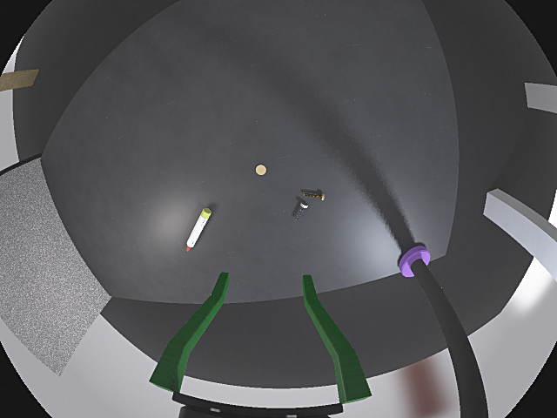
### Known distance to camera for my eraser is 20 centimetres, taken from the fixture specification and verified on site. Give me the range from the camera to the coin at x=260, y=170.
Approx. 33.1 centimetres

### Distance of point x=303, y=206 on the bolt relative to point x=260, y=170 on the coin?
Approx. 10 centimetres

